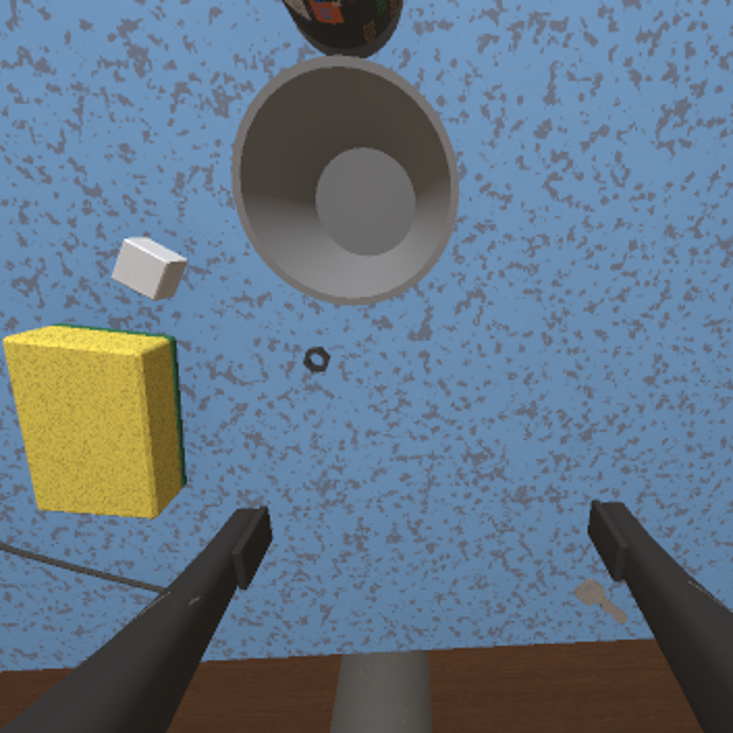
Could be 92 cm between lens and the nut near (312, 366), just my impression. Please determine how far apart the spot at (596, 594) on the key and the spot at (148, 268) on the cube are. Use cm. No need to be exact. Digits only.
34

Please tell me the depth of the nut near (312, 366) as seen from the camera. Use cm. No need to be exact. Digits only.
26

